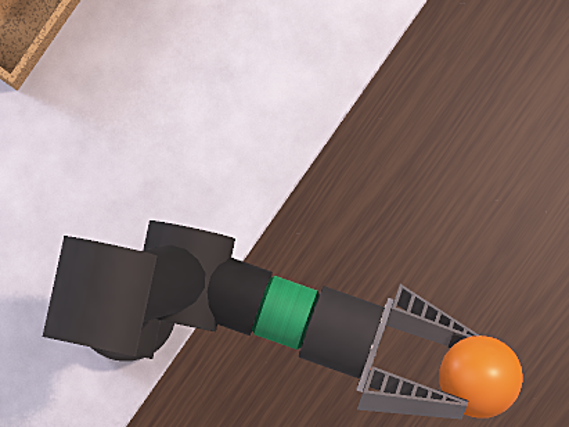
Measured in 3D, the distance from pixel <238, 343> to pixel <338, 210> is 0.21 m.
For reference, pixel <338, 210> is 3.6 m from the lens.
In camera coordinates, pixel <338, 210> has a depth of 3.6 m.
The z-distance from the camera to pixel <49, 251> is 2.77 m.
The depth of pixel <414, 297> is 2.45 m.
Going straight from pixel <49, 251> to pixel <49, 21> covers 0.23 m.
